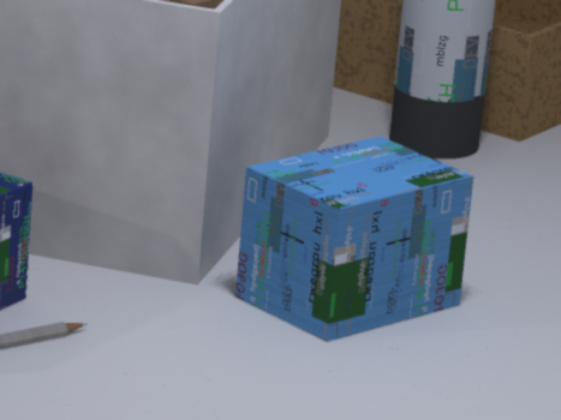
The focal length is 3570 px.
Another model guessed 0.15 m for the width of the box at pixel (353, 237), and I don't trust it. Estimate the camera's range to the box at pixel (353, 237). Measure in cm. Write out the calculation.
True size ≈ 13.3 cm
Edges: (242, 229), (465, 248)
Size in the image = sqrt((465 - 242)^2 + (248 - 229)^2) = 224 px
Depth = focal length * true size / size in the image = 3570 * 13.3 / 224 = 212.0 cm
